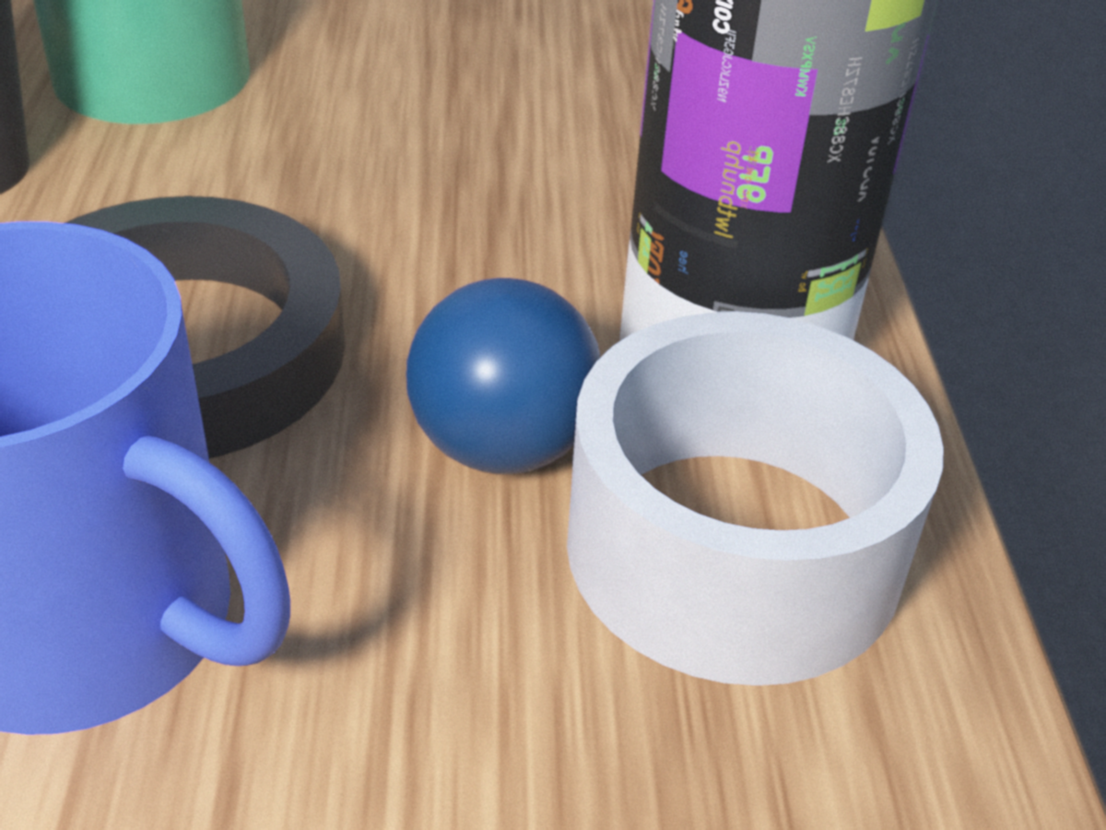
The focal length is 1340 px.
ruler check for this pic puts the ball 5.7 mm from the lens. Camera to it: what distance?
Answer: About 360 mm, going by the photo. Is 5.7 mm a typo?
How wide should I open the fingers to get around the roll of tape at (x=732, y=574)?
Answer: It measures about 89 mm.
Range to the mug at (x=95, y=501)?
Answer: It's roughly 285 mm from the lens.
